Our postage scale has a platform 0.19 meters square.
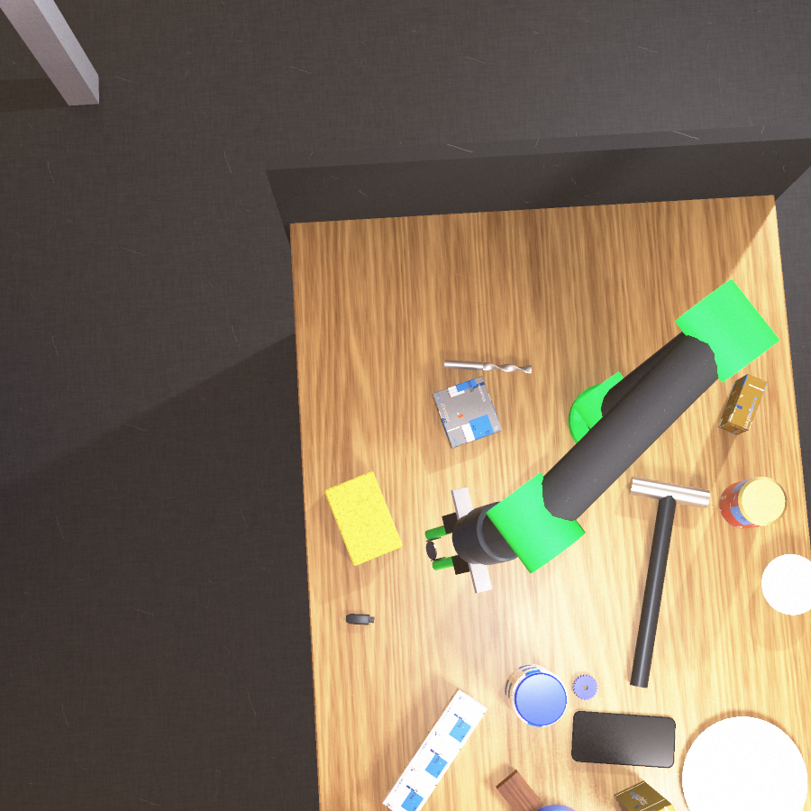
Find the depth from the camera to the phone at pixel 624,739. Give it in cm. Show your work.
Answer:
Actual size ~ 7.0 cm
Edge pixels: (621, 764), (625, 713)
Size in the image = sqrt((625 - 621)**2 + (764 - 713)**2) = 51 px
Focal length ~ 1440 px
Depth = focal length * actual size / size in the image = 1440 * 7.0 / 51 = 197.6 cm
